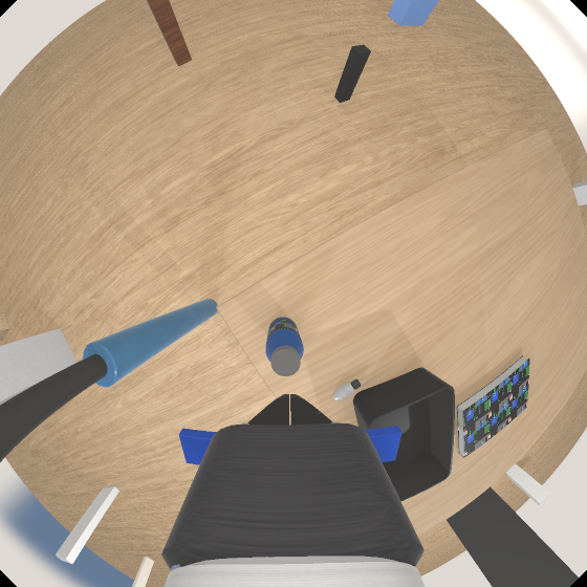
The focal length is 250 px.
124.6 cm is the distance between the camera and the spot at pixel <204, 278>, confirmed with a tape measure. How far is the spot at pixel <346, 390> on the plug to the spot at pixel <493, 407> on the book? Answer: 41.7 cm
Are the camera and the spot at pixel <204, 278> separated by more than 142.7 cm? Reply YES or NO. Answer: NO
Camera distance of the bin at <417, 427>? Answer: 44.7 cm
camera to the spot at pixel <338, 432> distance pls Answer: 8 cm
